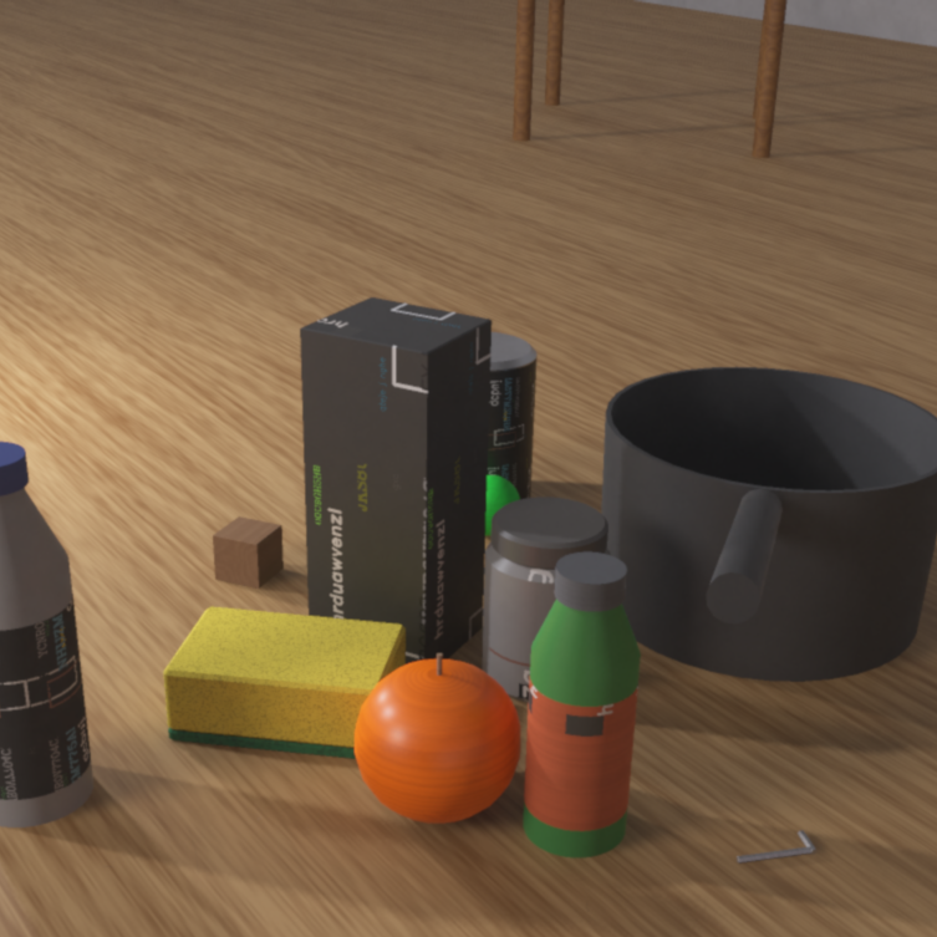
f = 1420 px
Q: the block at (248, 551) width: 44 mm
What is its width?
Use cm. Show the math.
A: True size ≈ 4.4 cm (as stated)
No estimate is needed, so the answer is 4.4 cm.
